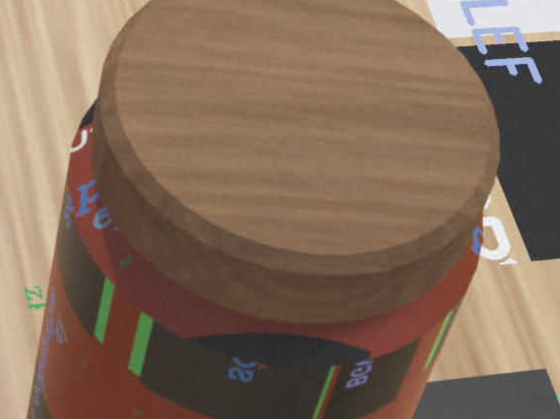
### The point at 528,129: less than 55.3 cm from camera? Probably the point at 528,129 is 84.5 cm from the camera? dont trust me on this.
yes

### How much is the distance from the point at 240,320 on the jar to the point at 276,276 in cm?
1.3

